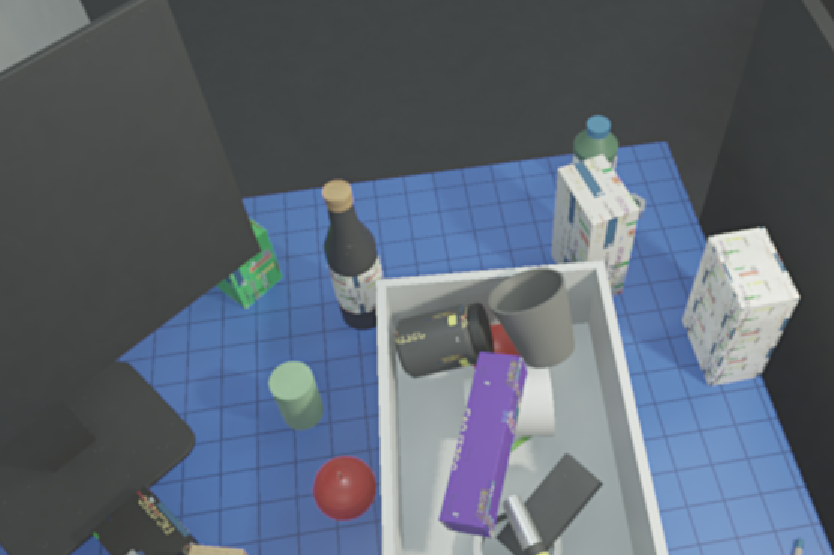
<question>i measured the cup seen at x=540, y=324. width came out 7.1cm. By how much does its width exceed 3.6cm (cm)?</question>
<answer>3.5cm.</answer>
